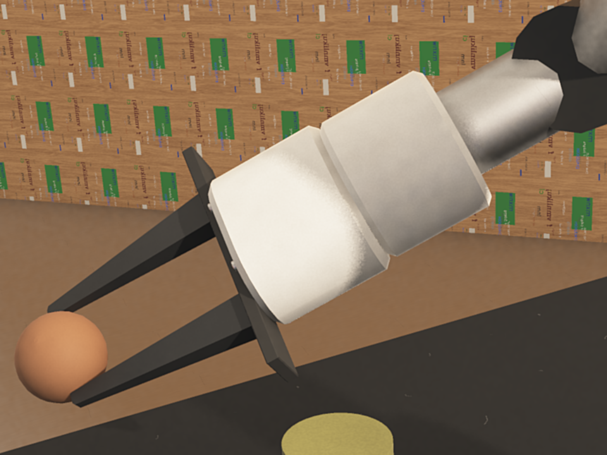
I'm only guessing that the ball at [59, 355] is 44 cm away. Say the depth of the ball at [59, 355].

50.8 cm.

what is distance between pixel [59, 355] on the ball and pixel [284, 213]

12.2 cm.

